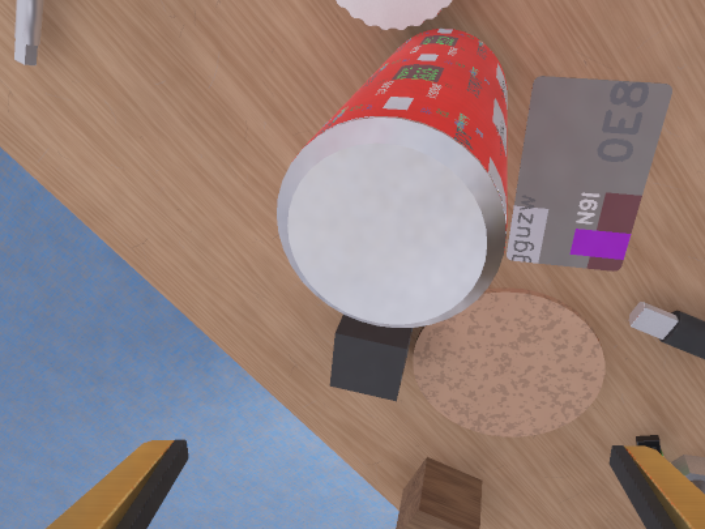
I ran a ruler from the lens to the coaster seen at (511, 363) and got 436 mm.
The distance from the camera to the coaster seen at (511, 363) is 436 mm.
